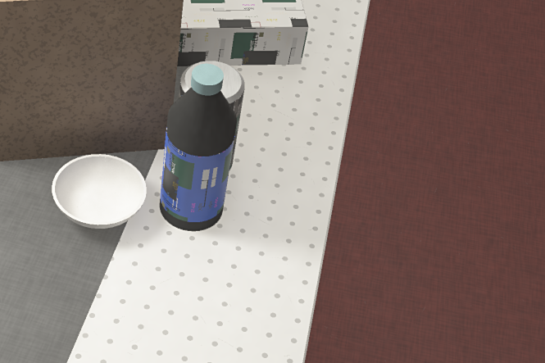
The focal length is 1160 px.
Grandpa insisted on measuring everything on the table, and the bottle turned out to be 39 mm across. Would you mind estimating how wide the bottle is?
39 mm

